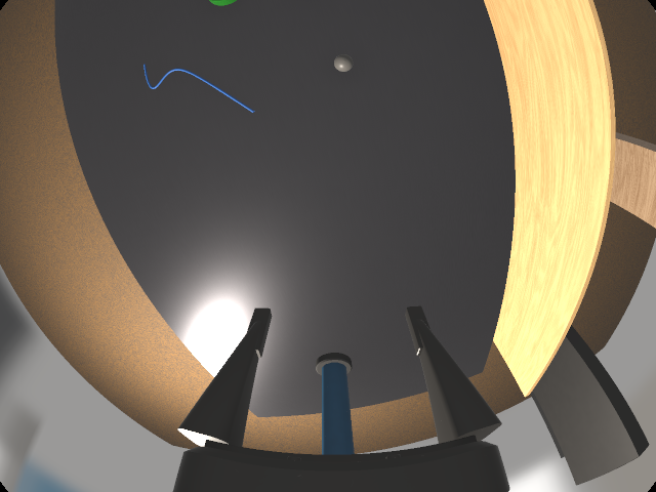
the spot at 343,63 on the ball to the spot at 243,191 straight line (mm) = 244
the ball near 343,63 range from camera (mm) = 270
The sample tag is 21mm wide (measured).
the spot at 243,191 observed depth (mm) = 378
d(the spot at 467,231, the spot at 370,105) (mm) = 285
